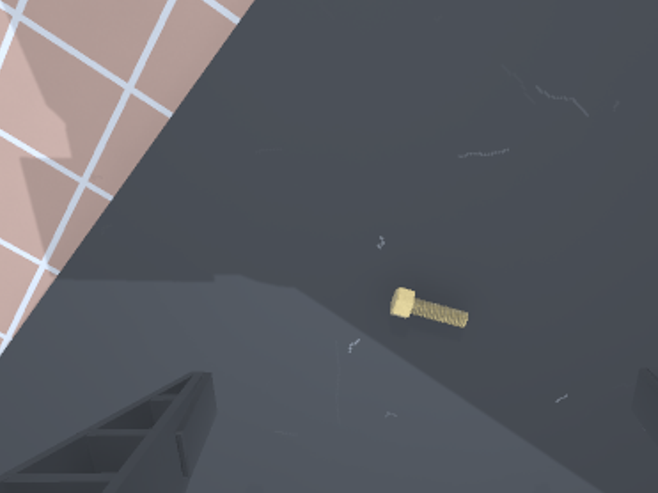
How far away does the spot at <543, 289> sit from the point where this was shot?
174 mm
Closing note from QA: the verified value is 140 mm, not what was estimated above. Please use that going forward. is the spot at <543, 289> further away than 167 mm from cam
no
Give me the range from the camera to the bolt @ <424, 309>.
138 mm
